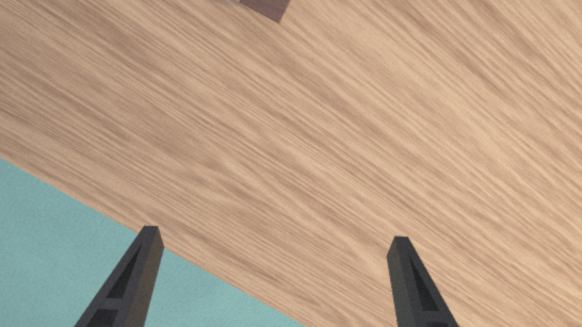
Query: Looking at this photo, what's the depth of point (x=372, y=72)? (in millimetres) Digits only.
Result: 297
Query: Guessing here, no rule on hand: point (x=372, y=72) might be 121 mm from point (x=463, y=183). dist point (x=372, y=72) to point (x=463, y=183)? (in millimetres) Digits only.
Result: 129
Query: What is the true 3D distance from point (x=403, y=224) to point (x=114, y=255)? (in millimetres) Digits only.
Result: 1170
